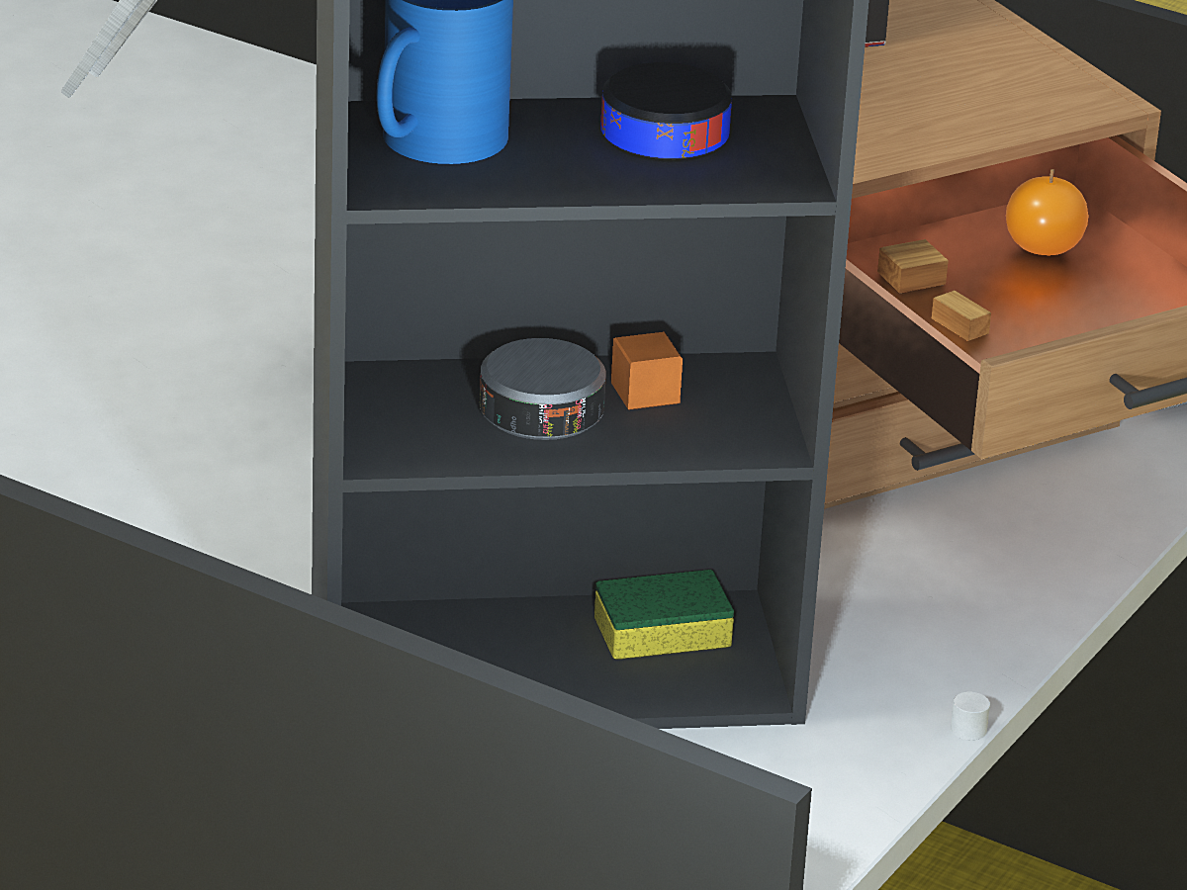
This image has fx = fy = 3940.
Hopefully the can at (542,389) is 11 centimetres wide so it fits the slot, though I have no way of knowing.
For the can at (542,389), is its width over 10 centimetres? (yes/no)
no
